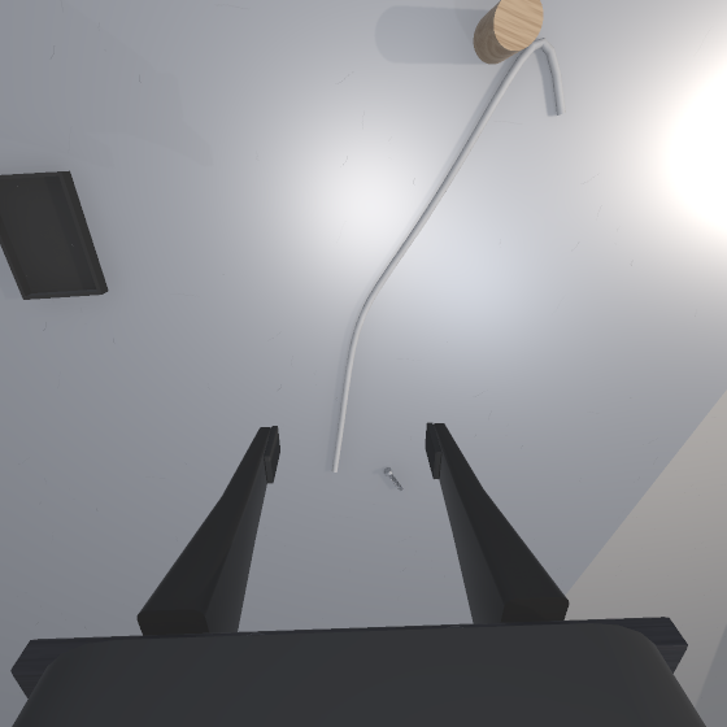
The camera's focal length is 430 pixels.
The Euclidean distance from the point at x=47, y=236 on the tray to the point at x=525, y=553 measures 400 mm.
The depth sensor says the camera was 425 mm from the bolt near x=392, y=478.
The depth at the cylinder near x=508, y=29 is 243 mm.
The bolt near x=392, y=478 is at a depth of 425 mm.
